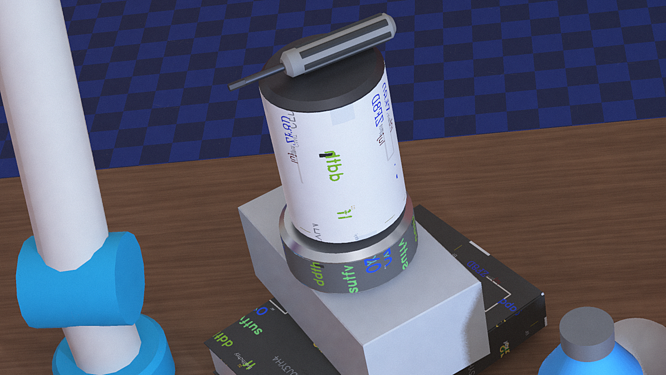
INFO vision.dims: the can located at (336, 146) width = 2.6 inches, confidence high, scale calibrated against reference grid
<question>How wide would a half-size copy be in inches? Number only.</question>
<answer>1.3</answer>
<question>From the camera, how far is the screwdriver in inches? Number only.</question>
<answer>30.1</answer>
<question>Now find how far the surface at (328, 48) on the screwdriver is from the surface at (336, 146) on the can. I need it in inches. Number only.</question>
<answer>2</answer>
